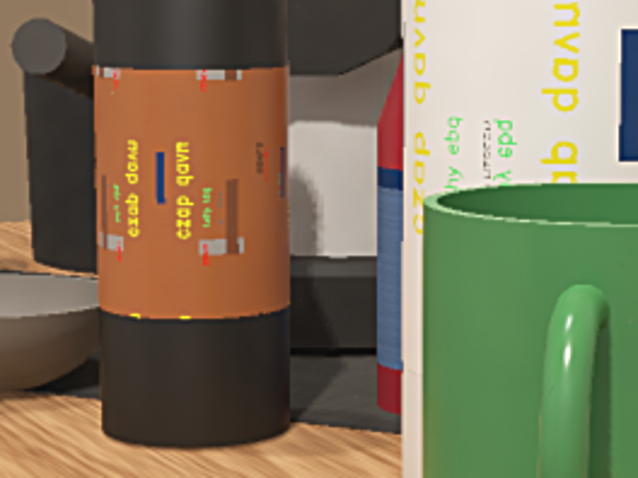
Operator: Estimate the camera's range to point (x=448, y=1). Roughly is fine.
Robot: about 54 cm
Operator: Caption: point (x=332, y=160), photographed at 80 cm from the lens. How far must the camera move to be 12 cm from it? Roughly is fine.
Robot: 68 cm
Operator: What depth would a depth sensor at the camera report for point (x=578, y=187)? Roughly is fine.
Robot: about 52 cm
